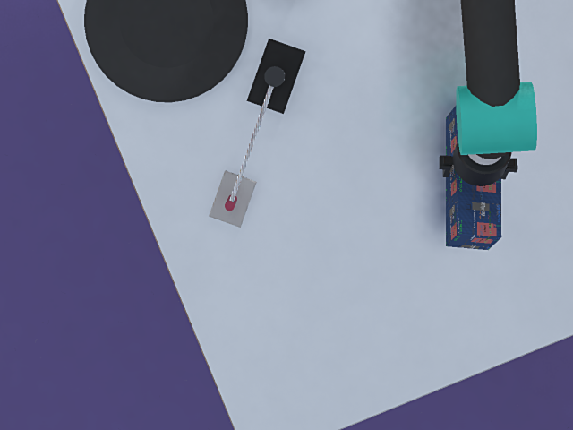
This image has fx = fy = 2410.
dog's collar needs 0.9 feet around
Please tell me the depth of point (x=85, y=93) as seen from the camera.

around 15.1 feet

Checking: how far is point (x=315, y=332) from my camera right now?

around 13 feet

